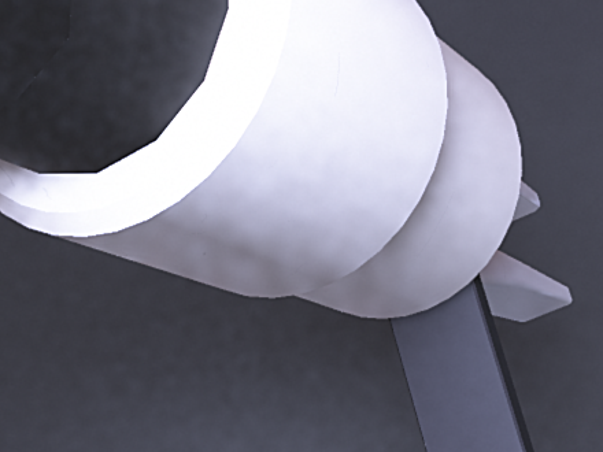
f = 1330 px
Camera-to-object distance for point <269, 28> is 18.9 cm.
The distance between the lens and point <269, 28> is 18.9 cm.
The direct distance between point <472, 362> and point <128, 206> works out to 10.4 cm.
